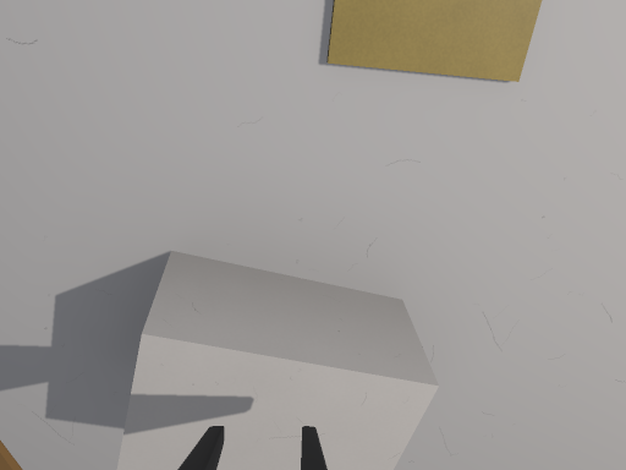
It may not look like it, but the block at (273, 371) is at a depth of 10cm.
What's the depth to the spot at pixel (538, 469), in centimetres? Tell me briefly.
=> 17cm.
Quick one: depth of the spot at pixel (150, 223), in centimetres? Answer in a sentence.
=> The camera is 12cm from the spot at pixel (150, 223).
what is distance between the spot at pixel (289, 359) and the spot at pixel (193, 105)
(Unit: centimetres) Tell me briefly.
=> 6cm
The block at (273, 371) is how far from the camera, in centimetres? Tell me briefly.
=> 10cm from the camera.
